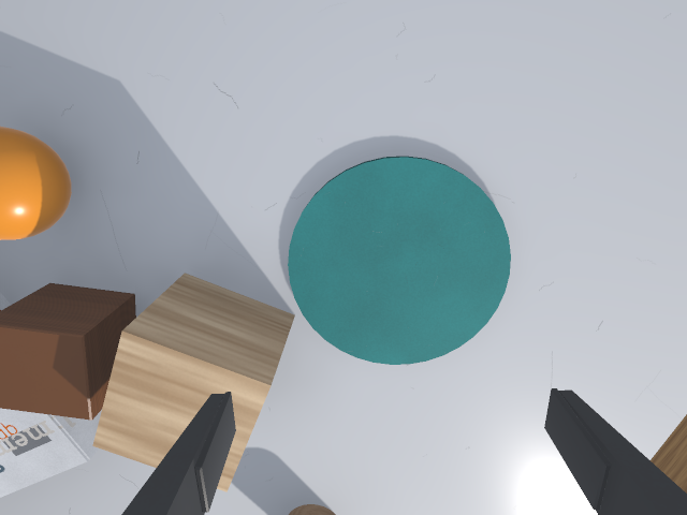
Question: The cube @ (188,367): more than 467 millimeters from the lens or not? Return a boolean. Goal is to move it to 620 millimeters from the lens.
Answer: False

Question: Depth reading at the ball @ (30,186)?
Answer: 145 millimeters

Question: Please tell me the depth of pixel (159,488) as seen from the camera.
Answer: 81 millimeters

